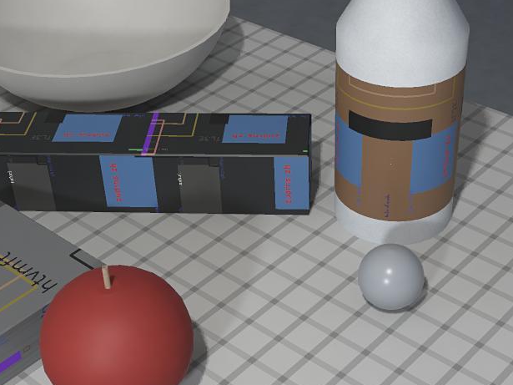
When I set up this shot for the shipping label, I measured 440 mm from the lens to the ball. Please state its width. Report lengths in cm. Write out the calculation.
Distance from the camera ≈ 44.0 cm (given)
Endpoints: (367, 253), (414, 299)
Size in the image = √((414 − 367)² + (299 − 253)²) = 66 px
Focal length ≈ 990 px
True size = distance from the camera × size in the image ÷ focal length = 44.0 × 66 ÷ 990 = 2.9 cm
